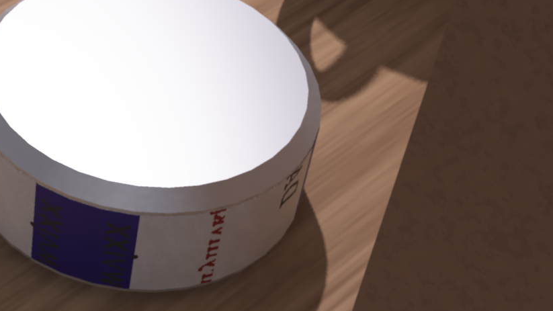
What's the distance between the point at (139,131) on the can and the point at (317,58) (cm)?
10

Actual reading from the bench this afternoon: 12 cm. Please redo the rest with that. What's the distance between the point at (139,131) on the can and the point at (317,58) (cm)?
12

